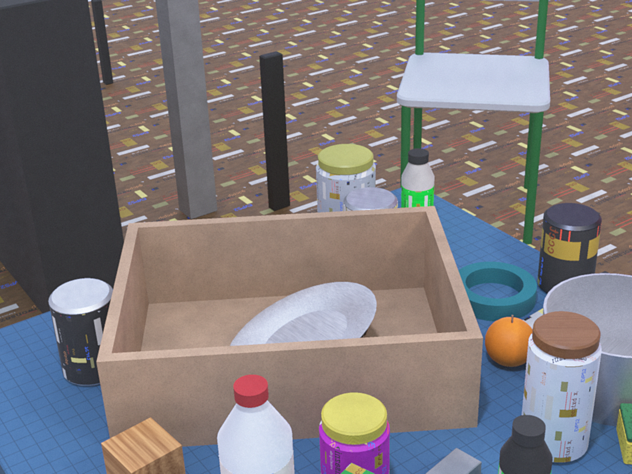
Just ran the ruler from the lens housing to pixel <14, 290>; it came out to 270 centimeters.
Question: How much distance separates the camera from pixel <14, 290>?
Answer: I'll go with the given 270 centimeters.

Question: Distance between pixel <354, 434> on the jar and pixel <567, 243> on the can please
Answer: It comes to 45.3 centimeters.

